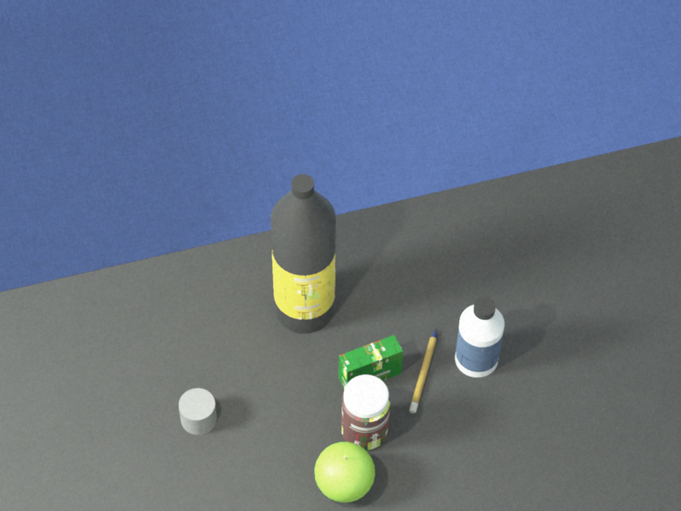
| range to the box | 2.3 m |
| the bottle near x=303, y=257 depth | 2.24 m |
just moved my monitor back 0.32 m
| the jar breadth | 0.06 m |
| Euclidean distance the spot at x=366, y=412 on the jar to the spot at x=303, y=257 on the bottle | 0.22 m |
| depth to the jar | 2.21 m |
